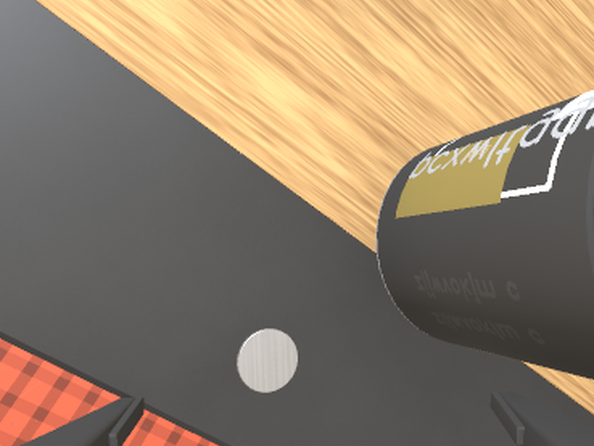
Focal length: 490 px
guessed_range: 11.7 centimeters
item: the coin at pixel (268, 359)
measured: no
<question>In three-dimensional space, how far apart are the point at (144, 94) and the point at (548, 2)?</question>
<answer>about 17.6 centimeters</answer>
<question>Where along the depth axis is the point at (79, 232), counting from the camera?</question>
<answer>about 14.3 centimeters</answer>
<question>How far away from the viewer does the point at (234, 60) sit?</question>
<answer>about 16 centimeters</answer>
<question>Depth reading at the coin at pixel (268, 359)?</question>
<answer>about 15.6 centimeters</answer>
